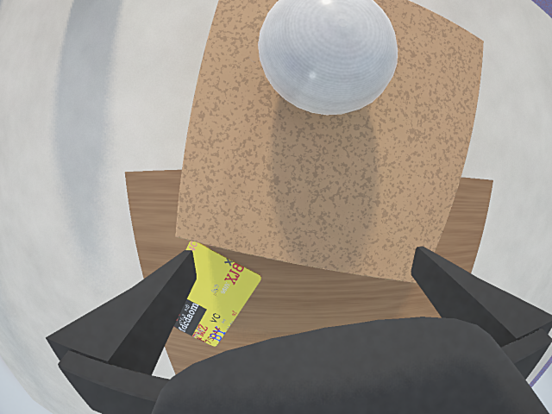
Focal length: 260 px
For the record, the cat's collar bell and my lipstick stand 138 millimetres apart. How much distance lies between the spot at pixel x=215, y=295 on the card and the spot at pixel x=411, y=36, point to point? approx 193 millimetres
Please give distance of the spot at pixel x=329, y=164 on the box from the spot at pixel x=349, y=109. My estimate is 33 millimetres.
